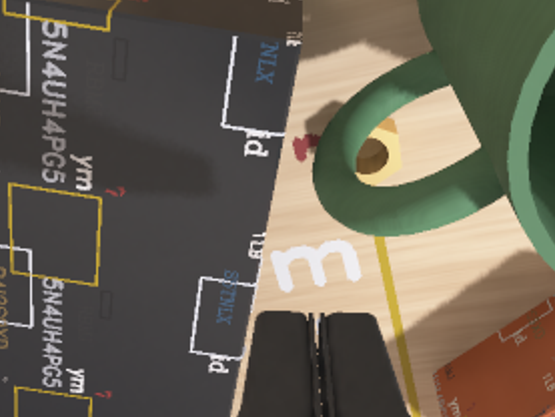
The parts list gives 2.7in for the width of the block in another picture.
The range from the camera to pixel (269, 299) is 9.6in.
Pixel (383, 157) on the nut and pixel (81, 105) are 3.9in apart.
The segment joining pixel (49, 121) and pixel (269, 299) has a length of 4.9in.
